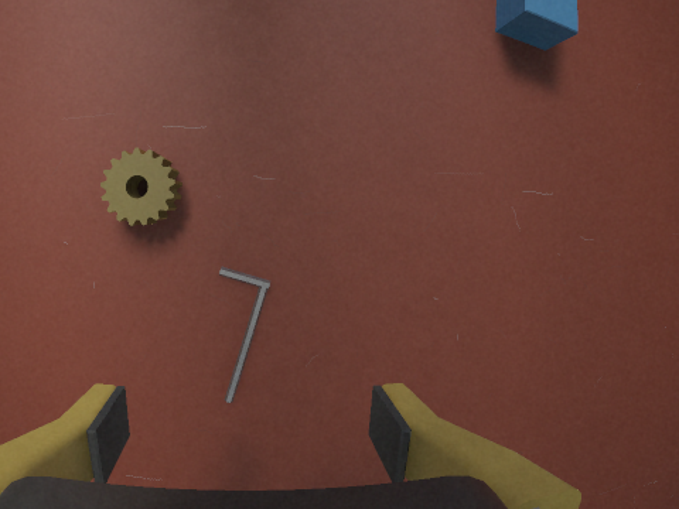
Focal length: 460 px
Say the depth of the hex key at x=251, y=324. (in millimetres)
224
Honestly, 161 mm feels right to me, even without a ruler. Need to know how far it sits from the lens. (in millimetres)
224
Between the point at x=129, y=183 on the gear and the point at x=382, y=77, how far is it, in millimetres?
137
